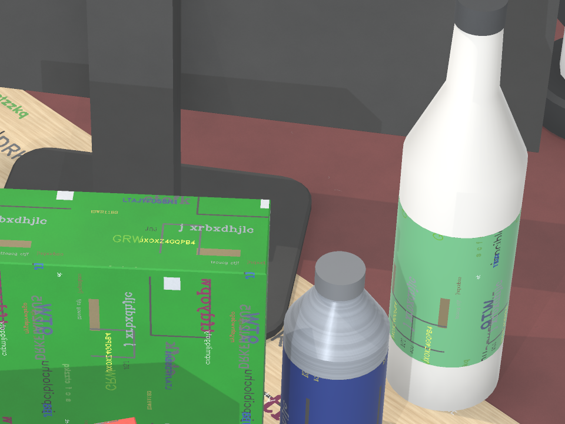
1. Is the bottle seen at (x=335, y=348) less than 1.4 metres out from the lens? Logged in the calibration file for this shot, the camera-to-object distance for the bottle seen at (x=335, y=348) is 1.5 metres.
nope
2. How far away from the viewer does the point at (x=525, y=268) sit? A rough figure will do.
In camera coordinates, the point at (x=525, y=268) has a depth of 1.8 metres.
